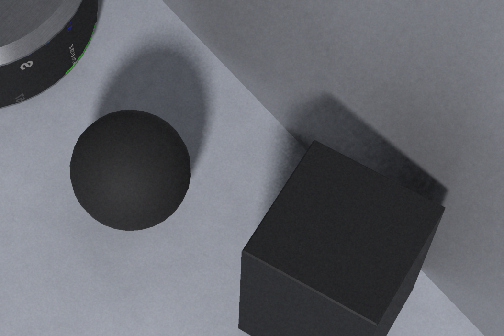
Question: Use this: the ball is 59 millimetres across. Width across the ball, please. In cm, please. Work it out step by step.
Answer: Physical span = 5.9 cm (your figure)
So the width is 5.9 cm.
